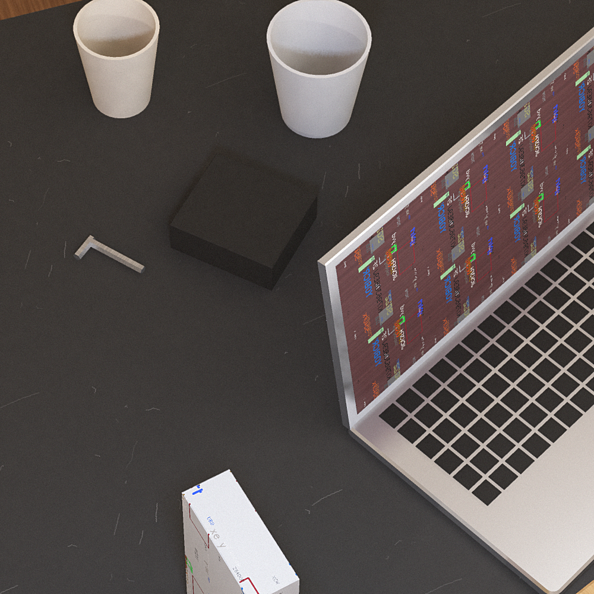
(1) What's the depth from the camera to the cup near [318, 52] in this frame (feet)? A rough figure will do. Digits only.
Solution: 6
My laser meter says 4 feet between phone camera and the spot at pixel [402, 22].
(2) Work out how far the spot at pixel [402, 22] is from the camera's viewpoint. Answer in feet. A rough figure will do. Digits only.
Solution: 4
